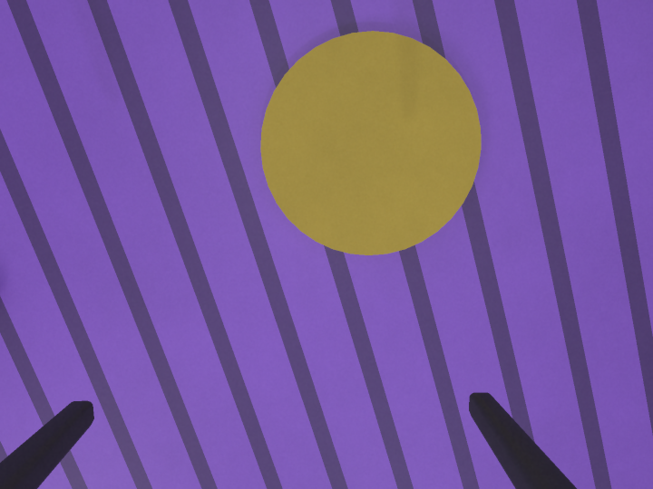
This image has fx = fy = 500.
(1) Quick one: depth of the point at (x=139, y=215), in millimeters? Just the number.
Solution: 212
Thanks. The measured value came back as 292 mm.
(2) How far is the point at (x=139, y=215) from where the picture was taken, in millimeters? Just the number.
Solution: 292
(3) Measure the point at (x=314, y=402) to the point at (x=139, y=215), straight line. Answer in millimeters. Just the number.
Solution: 157
